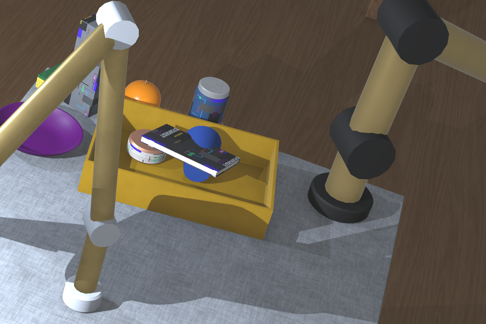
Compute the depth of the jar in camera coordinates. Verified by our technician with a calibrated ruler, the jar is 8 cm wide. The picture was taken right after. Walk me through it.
Actual span = 8.0 cm (given)
Edges: (194, 94), (226, 104)
Span in the image = √((226 - 194)² + (104 - 94)²) = 34 px
Focal length ≈ 1250 px
Distance = focal length · actual span / span in the image = 1250 · 8.0 / 34 = 294.1 cm
